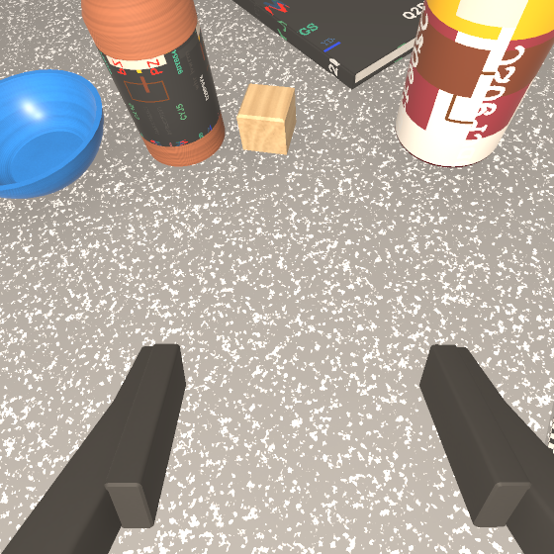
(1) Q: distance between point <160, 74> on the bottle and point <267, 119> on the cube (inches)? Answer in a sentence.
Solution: Going straight from point <160, 74> on the bottle to point <267, 119> on the cube covers 2.1 inches.
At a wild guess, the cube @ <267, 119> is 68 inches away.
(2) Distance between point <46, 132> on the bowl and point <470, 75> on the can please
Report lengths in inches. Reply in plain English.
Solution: Straight-line distance, point <46, 132> on the bowl to point <470, 75> on the can: 8.9 inches.
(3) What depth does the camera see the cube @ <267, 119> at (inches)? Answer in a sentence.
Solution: The cube @ <267, 119> is at a depth of 7.9 inches.
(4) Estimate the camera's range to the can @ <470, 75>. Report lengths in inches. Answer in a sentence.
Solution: The depth of the can @ <470, 75> is 6.3 inches.
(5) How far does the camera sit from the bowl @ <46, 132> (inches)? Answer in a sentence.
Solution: The bowl @ <46, 132> has a depth from the camera of 9.4 inches.
